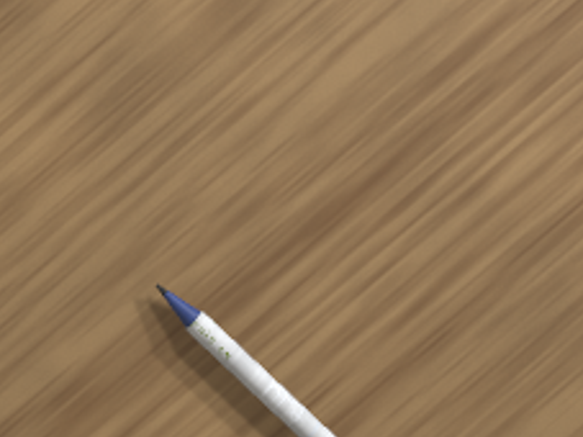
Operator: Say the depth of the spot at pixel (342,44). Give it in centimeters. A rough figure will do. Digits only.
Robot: 29
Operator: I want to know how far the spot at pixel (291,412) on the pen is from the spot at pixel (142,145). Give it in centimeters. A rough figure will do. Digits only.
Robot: 10
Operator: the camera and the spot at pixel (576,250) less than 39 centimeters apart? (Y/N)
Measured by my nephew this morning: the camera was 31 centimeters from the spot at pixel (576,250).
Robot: Y
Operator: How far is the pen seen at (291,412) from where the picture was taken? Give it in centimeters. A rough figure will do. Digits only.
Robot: 29
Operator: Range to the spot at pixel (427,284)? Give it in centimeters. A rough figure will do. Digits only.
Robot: 30
